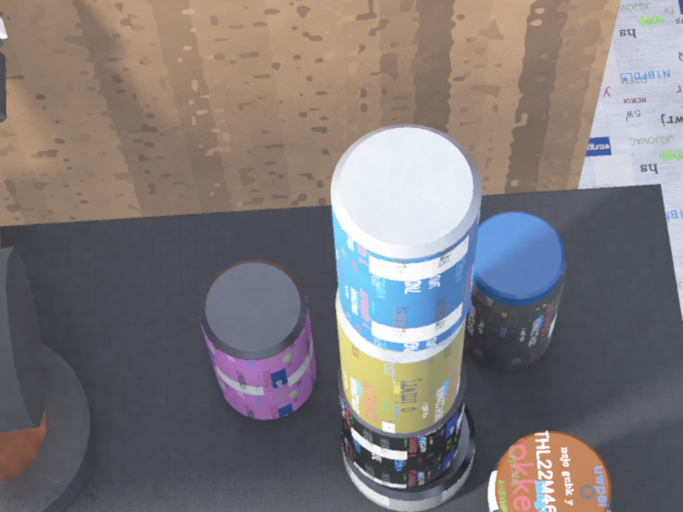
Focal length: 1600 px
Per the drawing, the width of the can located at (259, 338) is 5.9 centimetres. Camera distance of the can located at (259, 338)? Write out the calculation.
True size = 5.9 cm, as given
Edges: (208, 348), (310, 331)
Apparent size = √((310 − 208)² + (348 − 331)²) = 103 px
Depth = focal length × true size ÷ apparent size = 1600 × 5.9 ÷ 103 = 91.7 cm
